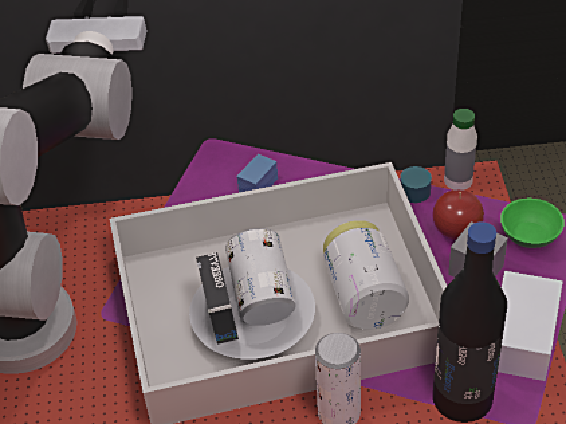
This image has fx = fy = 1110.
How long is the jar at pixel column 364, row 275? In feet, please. Around 0.5 feet long.
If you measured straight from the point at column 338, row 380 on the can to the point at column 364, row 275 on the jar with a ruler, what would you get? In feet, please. The distance is about 0.6 feet.
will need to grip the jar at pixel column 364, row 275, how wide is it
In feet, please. 0.3 feet or so.
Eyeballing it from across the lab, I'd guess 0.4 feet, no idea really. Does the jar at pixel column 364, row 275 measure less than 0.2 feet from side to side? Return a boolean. False
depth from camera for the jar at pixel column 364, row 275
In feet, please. I'd say 4.7 feet.
